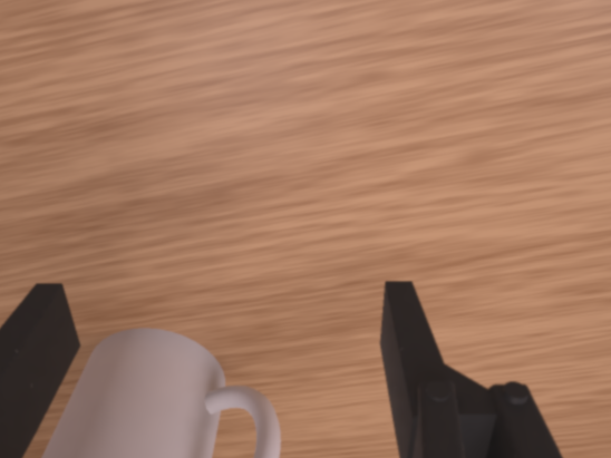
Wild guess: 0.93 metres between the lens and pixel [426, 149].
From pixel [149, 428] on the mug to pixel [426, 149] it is 0.15 metres.
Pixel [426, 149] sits 0.21 metres from the camera.
